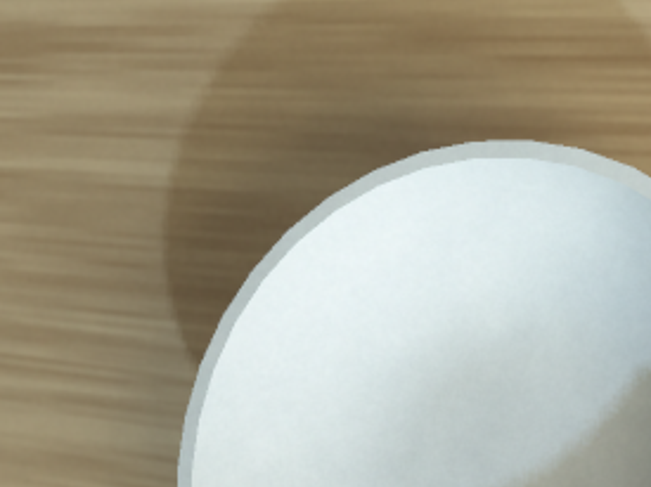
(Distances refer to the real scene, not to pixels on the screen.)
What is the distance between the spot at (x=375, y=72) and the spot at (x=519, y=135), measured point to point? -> 36 mm
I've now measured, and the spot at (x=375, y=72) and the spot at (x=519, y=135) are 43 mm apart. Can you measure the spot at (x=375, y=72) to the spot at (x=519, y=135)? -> 43 mm
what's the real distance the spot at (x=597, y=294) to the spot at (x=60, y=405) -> 147 mm
